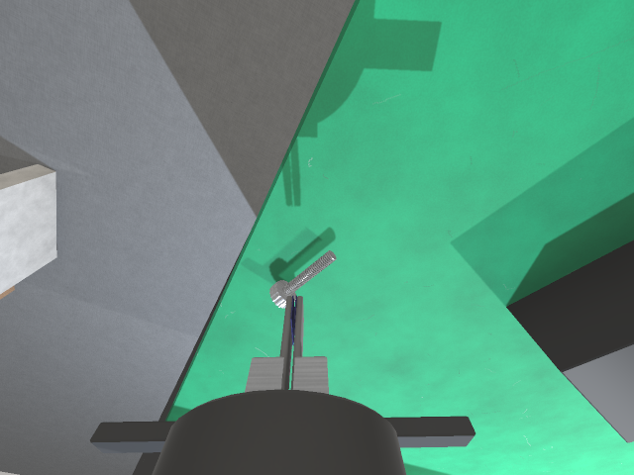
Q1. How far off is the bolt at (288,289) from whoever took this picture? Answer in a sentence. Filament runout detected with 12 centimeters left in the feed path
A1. The z-distance from the camera to the bolt at (288,289) is 17.9 centimeters.

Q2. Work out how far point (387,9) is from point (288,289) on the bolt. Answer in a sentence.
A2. Between point (288,289) on the bolt and point (387,9), the distance is 16.1 centimeters.

